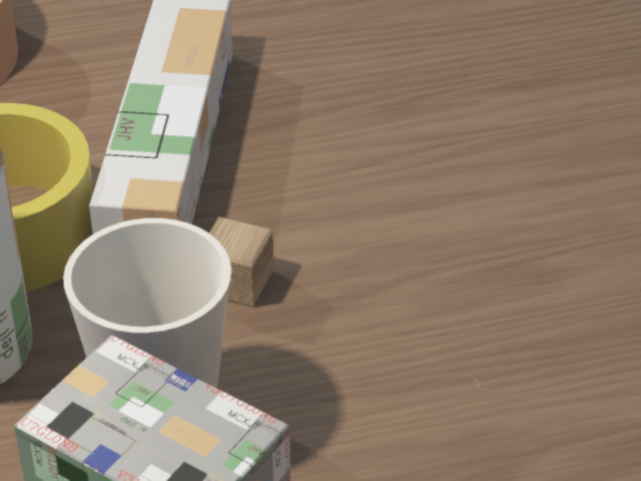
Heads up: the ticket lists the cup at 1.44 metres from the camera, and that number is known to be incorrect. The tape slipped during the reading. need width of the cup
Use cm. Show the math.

Distance from the camera: about 70.4 cm
Edge pixels: (65, 288), (225, 307)
Apparent size = sqrt((225 - 65)^2 + (307 - 288)^2) = 161 px
Focal length: about 1670 px
True size = distance from the camera * apparent size / focal length = 70.4 * 161 / 1670 = 6.8 cm
